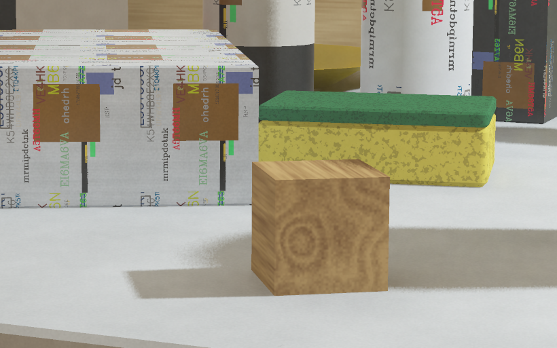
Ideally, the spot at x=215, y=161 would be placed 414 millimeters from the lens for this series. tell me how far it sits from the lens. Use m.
0.552 m
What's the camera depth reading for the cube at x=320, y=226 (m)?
0.421 m
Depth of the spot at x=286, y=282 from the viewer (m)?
0.422 m
